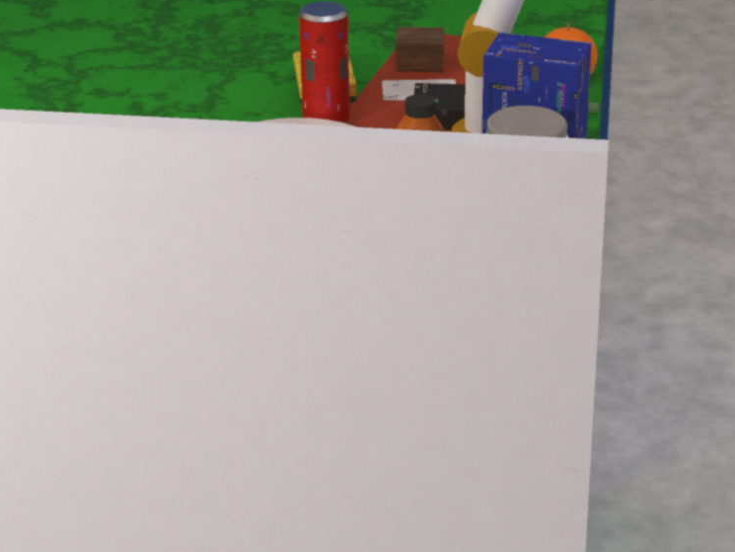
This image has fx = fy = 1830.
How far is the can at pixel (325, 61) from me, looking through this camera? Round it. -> 199 cm
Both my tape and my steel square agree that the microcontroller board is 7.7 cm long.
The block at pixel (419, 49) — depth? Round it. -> 216 cm
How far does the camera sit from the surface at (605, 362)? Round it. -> 327 cm
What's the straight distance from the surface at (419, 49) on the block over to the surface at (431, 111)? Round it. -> 37 cm
